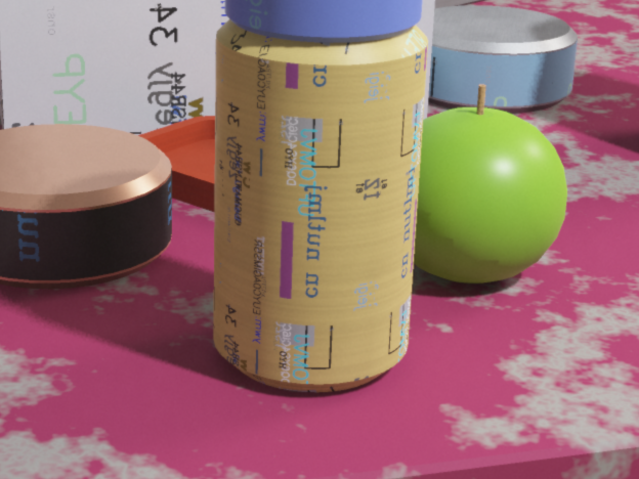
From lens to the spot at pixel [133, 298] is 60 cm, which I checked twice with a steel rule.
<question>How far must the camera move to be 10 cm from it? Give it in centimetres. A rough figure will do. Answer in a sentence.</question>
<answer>That comes to 50 cm.</answer>
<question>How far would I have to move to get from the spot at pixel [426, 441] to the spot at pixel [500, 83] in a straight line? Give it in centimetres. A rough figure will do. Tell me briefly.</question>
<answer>Straight line: 39 cm.</answer>
